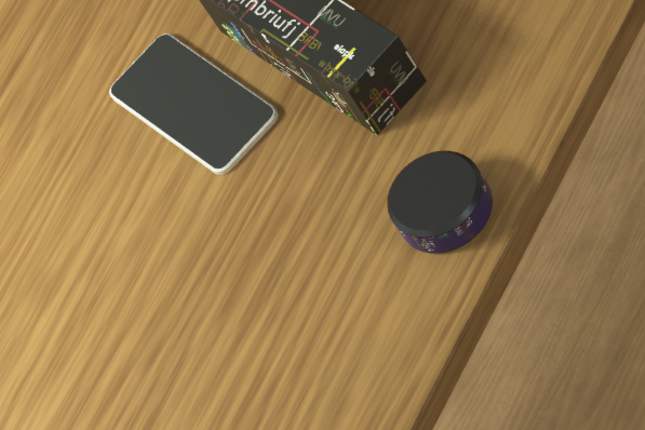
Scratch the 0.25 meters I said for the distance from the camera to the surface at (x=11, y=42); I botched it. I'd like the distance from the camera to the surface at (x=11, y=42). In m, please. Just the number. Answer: 4.24
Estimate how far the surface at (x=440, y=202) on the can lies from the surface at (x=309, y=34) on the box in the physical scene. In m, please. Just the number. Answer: 0.21
